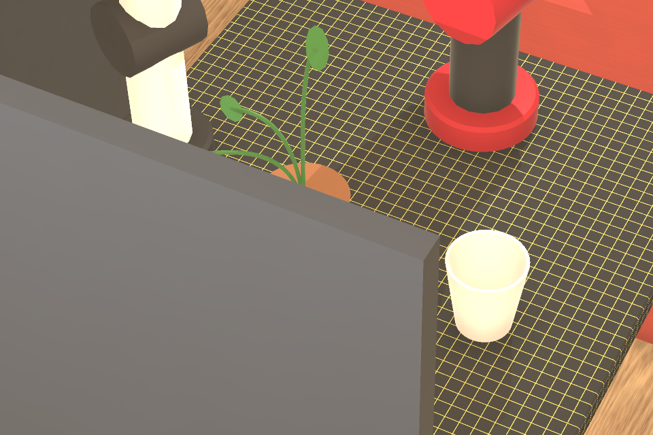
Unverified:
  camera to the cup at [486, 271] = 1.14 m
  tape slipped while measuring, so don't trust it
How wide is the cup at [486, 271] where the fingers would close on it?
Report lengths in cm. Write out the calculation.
Distance: about 156.7 cm
Edge pixels: (447, 273), (520, 296)
Apparent size = sqrt((520 - 447)^2 + (296 - 273)^2) = 77 px
Focal length: about 1730 px
Physical size = distance * apparent size / focal length = 156.7 * 77 / 1730 = 7.0 cm
